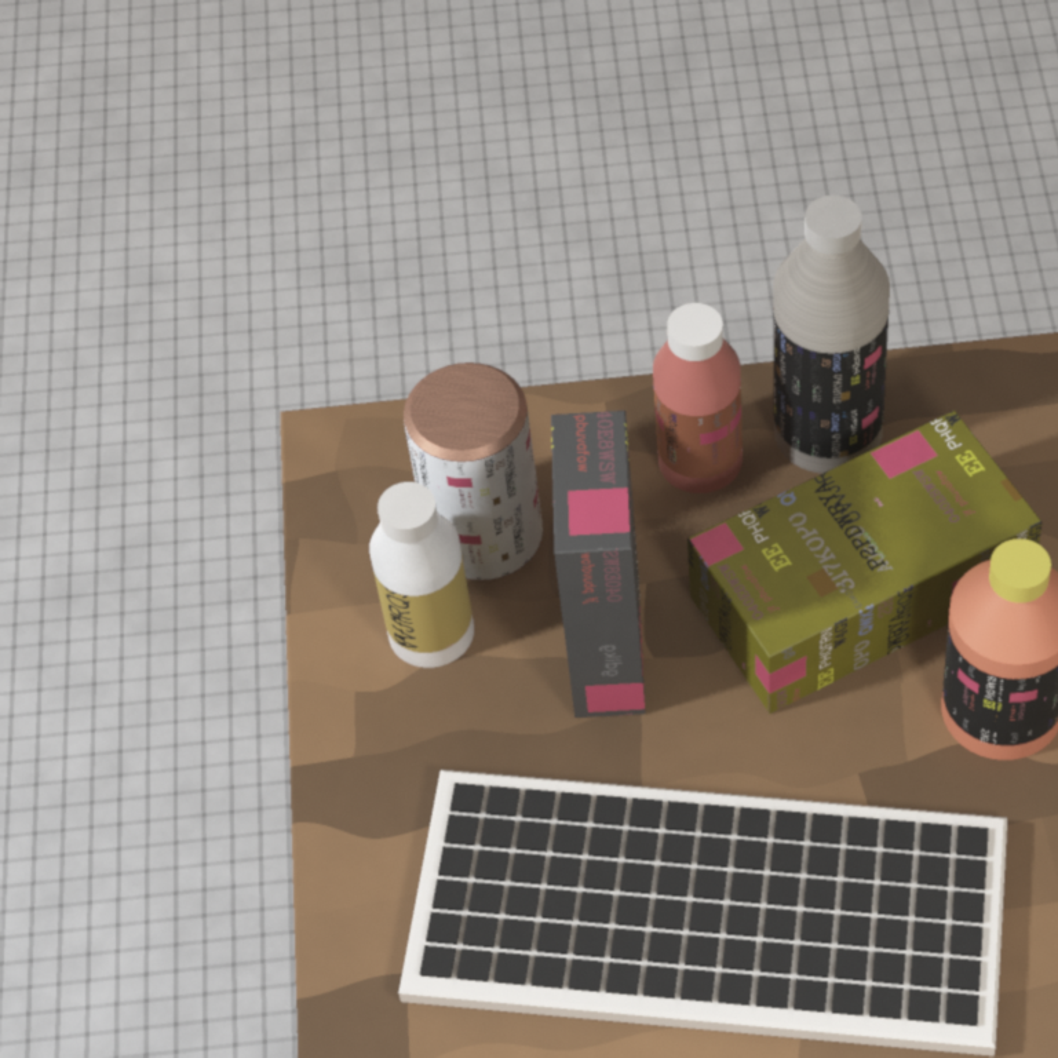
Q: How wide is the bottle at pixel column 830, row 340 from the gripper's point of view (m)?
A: 0.06 m.
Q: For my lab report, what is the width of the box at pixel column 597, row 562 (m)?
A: 0.04 m.
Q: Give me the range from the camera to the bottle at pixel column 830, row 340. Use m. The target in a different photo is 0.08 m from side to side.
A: 1.47 m.
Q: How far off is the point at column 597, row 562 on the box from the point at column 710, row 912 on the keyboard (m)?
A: 0.19 m.
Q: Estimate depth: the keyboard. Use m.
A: 1.39 m.
